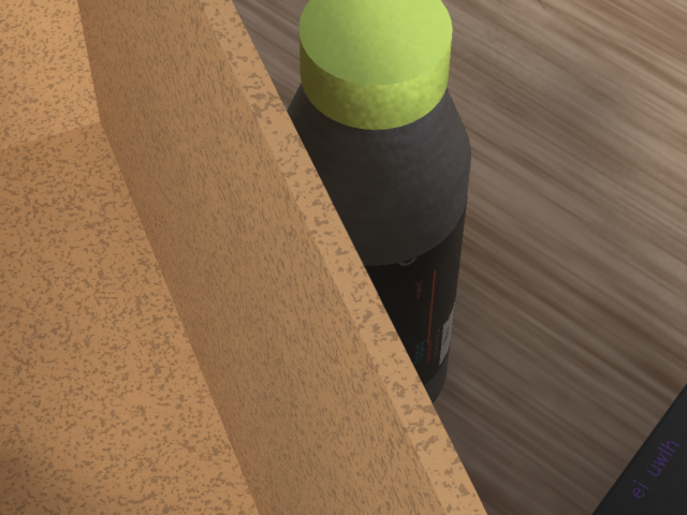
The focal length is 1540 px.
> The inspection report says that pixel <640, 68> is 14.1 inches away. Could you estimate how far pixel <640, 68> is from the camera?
14.1 inches
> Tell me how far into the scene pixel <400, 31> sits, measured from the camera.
9.2 inches
